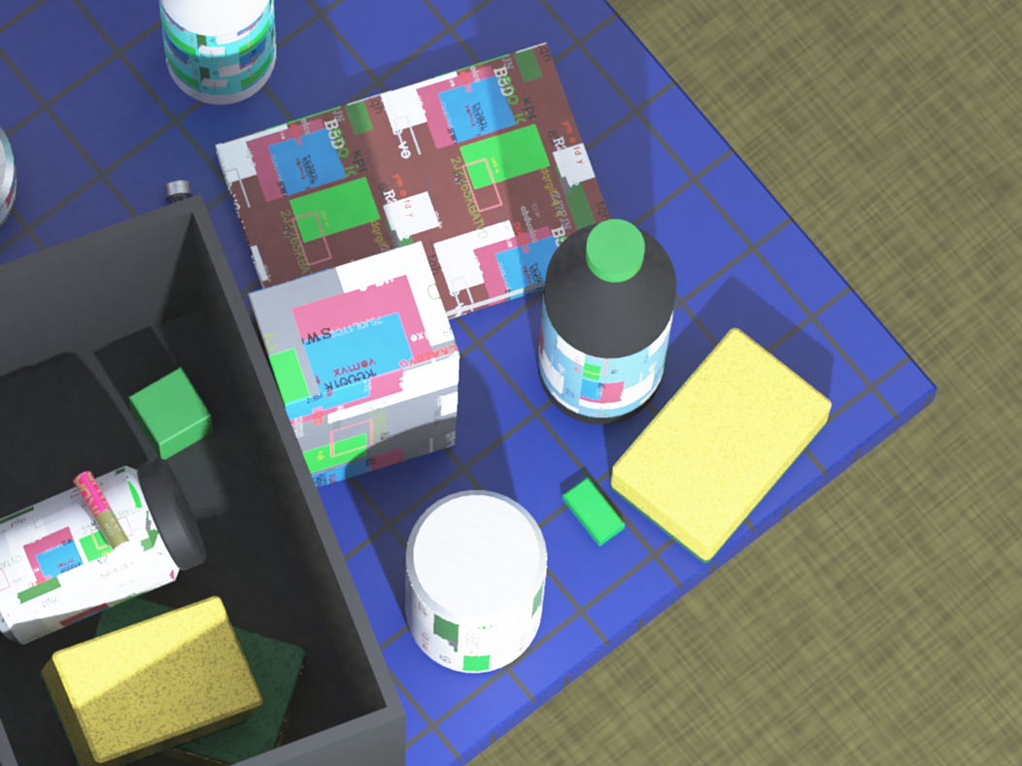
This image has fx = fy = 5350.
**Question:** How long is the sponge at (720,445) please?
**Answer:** 0.11 metres

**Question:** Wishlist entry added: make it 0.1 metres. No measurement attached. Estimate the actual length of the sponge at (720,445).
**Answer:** 0.11 metres

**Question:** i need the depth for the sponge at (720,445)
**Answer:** 2.9 metres

